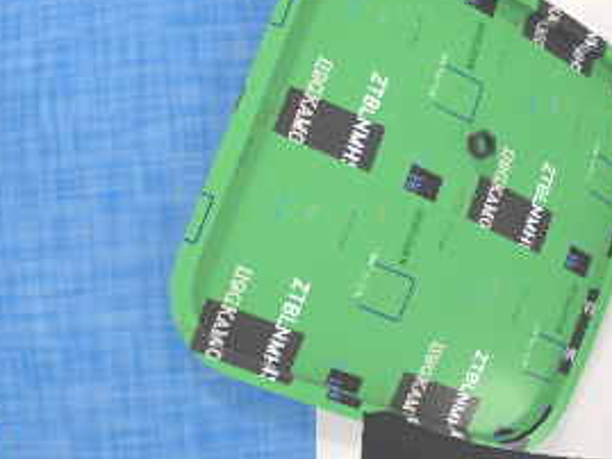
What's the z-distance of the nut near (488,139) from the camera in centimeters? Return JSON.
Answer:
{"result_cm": 20.6}
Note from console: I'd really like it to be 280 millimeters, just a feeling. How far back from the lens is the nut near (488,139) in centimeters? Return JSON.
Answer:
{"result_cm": 20.6}
